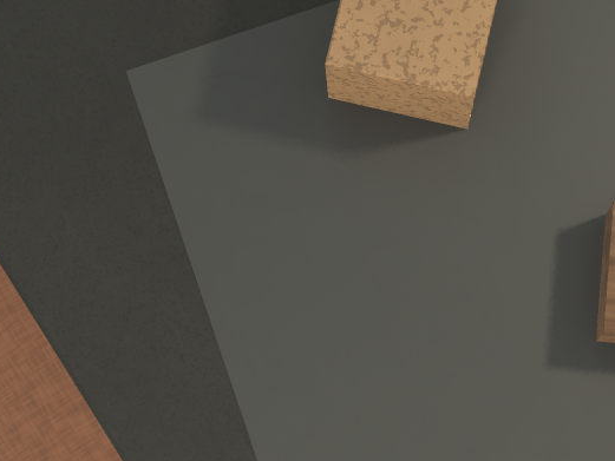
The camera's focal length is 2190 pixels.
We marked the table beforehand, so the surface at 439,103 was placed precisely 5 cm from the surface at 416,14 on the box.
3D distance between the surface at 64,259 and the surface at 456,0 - 25 cm.
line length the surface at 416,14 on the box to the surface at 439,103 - 5 cm.
